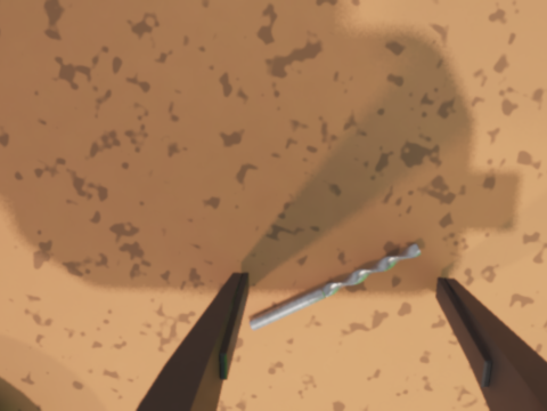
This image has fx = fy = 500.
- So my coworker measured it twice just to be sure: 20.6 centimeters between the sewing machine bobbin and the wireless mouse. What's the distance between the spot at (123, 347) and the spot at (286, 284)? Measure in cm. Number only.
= 5
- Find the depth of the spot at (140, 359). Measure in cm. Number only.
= 14.4
